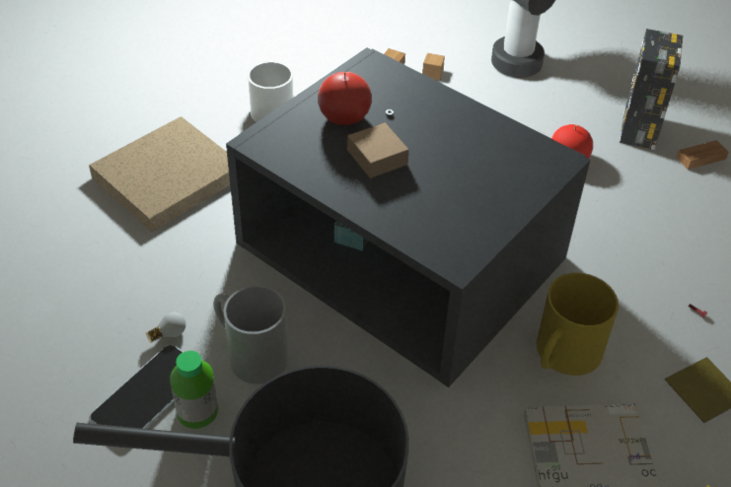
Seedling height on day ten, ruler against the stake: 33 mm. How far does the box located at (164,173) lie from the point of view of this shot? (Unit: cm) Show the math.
True size: about 18.4 cm
Edge pixels: (116, 200), (215, 143)
Size in the image = sqrt((215 - 116)^2 + (200 - 143)^2) = 114 px
Focal length: about 940 px
Distance from the camera = focal length * true size / size in the image = 940 * 18.4 / 114 = 151.7 cm
